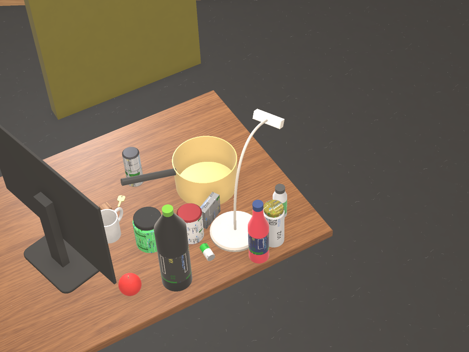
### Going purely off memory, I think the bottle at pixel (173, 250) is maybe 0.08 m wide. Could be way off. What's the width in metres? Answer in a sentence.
I'd say 0.09 meters.

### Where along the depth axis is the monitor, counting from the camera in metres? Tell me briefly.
2.45 meters from the camera.

